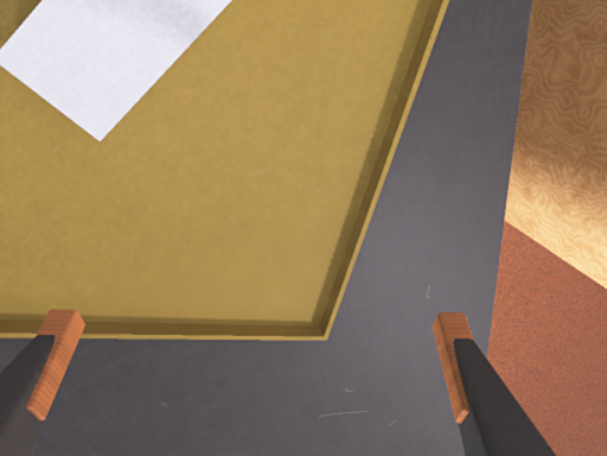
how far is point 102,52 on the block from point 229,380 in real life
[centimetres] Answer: 19.4
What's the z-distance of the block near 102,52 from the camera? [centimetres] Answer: 13.8
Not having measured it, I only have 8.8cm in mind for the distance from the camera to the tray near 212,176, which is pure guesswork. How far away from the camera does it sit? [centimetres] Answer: 19.2
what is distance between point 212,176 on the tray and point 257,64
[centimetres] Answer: 5.2
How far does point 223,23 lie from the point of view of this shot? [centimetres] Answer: 16.4
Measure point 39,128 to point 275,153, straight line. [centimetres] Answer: 9.5
